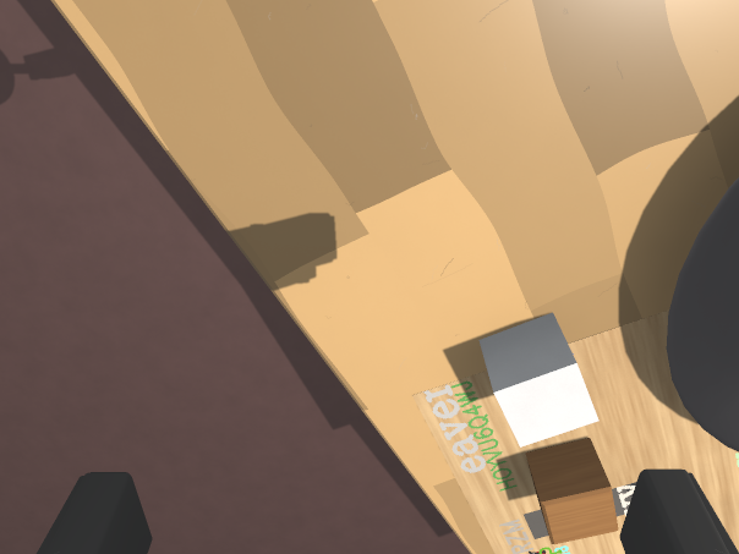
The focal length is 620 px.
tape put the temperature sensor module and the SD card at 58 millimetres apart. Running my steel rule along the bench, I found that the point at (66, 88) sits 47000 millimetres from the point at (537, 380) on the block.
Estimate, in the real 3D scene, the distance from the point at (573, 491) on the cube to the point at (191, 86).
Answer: Around 249 millimetres, point to point.
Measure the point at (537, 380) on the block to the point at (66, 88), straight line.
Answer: 47000 millimetres can't be right. It looks like about 1165 millimetres.
